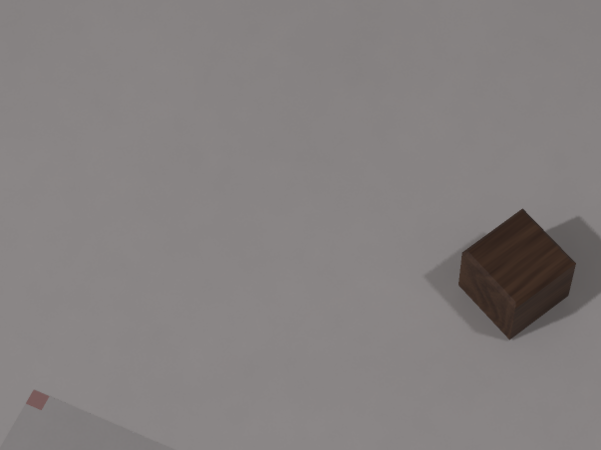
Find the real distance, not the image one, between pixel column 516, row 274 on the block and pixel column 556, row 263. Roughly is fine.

Somewhere around 0.01 meters.

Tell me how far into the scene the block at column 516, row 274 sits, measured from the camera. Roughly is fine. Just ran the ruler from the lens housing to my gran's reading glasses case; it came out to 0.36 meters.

The camera is 0.5 meters from the block at column 516, row 274.

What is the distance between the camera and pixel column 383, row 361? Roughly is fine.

The camera is 0.52 meters from pixel column 383, row 361.

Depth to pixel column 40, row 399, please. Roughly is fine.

Approximately 0.51 meters.

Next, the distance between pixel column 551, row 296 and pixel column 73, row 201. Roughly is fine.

About 0.14 meters, straight-line.

